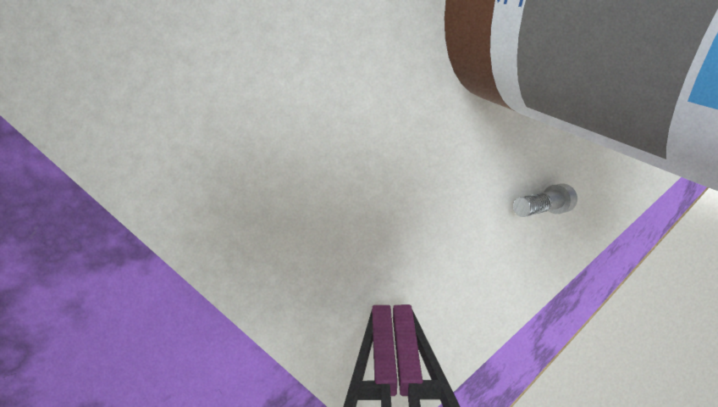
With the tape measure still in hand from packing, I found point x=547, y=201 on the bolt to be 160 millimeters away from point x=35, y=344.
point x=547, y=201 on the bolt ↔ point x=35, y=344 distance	160 millimeters.
